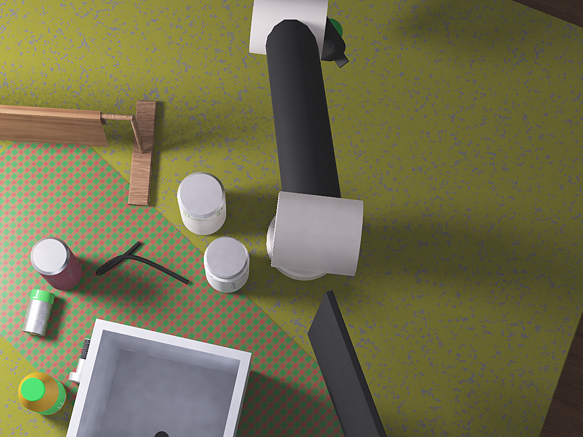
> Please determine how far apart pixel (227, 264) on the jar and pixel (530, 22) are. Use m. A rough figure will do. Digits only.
0.6
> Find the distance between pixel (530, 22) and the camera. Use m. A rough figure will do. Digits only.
1.9
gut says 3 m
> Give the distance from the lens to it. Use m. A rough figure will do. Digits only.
1.9
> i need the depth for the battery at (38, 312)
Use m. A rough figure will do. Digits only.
1.7
